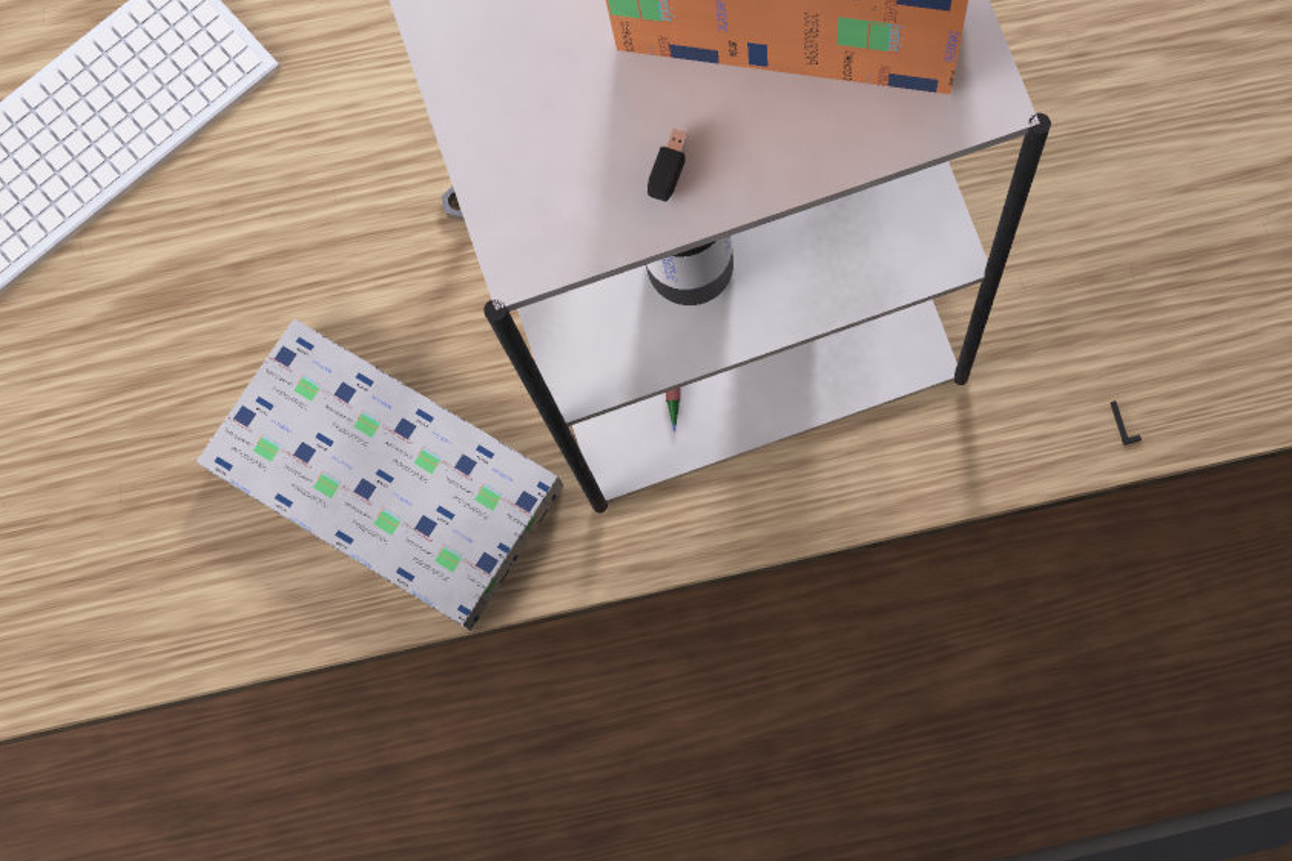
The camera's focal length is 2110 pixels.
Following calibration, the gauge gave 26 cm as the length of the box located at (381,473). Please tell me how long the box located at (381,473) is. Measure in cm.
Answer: The longest visible dimension of the box located at (381,473) is 26 cm.
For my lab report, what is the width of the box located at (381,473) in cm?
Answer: The box located at (381,473) measures 13.7 cm across.
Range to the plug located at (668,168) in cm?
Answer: Along the camera's viewing axis, the plug located at (668,168) is 114.5 cm out.
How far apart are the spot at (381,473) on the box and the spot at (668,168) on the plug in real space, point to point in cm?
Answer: The 3D distance between the spot at (381,473) on the box and the spot at (668,168) on the plug comes to 63.4 cm.
